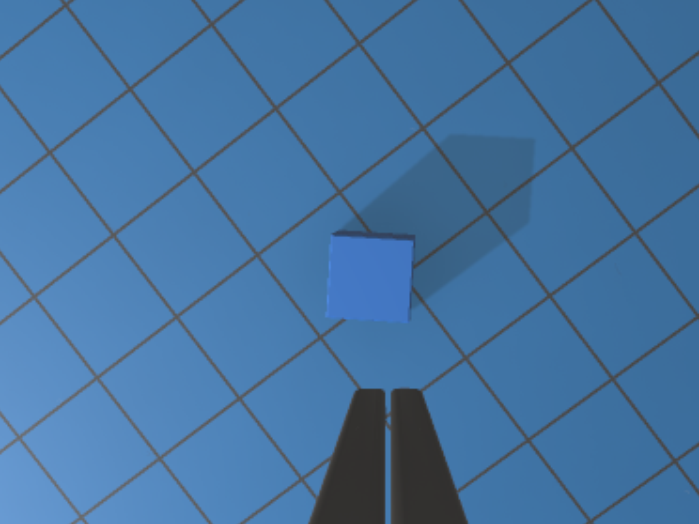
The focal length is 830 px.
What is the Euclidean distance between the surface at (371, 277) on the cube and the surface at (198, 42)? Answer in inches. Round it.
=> roughly 6 inches
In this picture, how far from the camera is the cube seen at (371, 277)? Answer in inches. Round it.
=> roughly 16 inches
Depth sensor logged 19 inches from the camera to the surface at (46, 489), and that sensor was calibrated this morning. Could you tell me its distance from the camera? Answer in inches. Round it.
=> 19 inches
